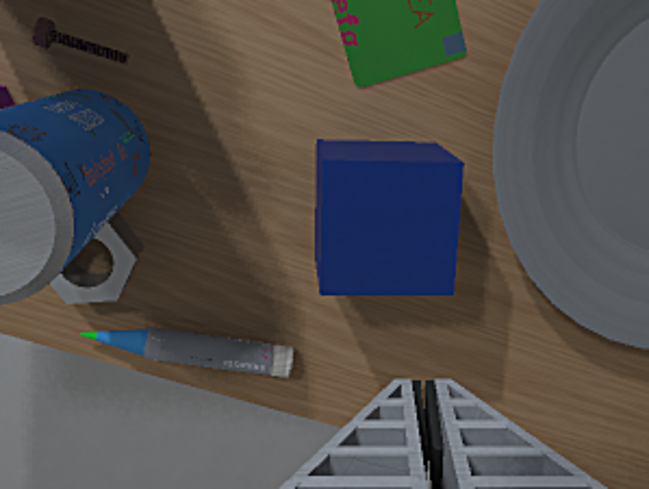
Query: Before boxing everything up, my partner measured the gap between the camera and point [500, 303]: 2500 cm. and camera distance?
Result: About 36.8 cm, going by the photo. Is 2500 cm a typo?
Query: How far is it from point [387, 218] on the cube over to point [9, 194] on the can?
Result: ~14.2 cm
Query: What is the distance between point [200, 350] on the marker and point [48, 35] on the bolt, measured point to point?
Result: ~15.4 cm
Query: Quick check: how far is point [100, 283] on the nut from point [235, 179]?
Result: ~7.7 cm
